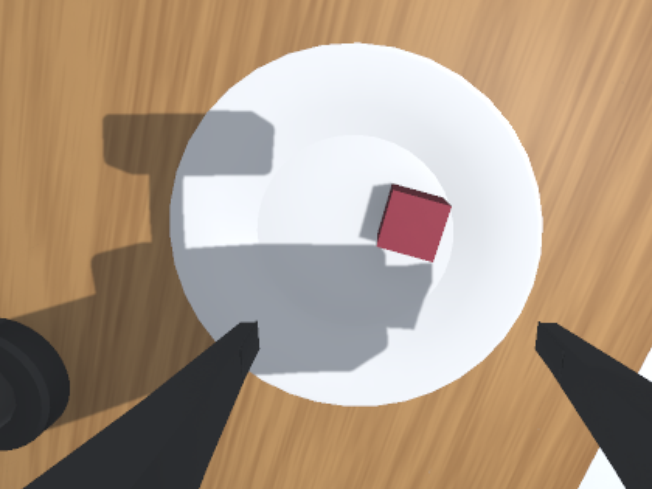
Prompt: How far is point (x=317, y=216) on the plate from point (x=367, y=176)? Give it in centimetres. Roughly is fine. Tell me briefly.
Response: Somewhere around 4 cm.

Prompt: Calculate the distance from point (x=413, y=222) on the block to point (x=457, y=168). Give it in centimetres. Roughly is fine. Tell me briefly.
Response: Looks like 4 cm.

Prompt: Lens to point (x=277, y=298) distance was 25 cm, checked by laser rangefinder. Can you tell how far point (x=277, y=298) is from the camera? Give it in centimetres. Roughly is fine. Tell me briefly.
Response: 25 cm.

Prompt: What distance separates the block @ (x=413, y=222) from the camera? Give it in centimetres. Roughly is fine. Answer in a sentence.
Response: The camera is 20 cm from the block @ (x=413, y=222).

